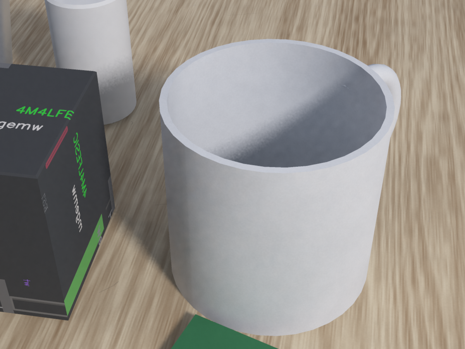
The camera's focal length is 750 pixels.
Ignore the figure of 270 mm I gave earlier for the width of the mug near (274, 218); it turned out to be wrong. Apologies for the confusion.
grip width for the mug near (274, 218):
86 mm
